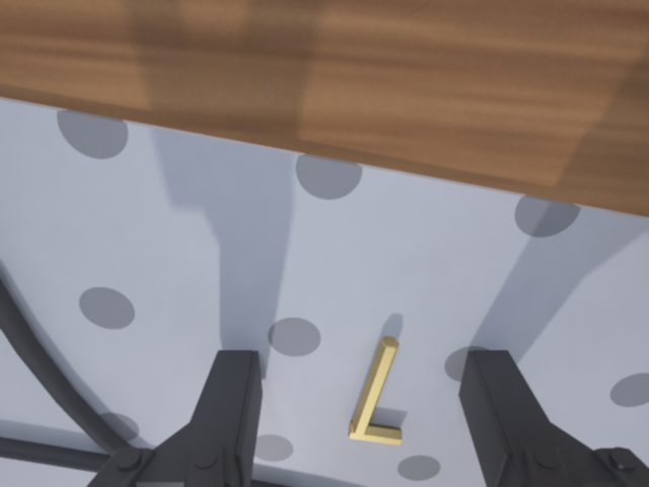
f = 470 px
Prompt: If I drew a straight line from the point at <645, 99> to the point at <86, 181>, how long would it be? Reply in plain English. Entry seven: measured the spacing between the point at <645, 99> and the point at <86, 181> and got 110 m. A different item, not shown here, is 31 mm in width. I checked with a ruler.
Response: That 110 m doesn't fit this picture. I'd estimate 111 mm.

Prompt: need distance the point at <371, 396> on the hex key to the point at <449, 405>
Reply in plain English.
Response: Just about 25 mm.

